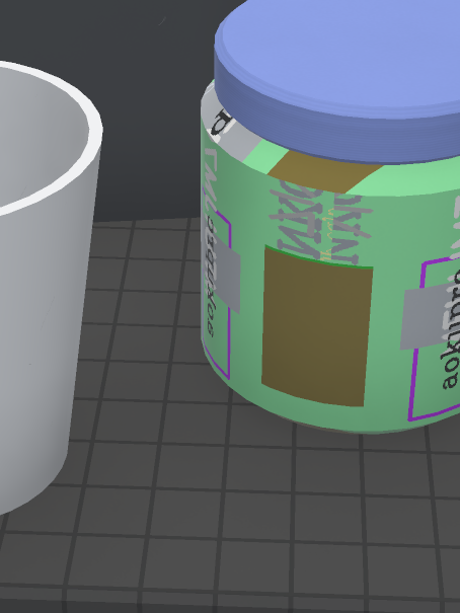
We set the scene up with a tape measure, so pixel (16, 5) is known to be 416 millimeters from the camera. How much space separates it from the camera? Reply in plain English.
Using the given value, 416 millimeters.
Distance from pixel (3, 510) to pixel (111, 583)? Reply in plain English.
34 millimeters
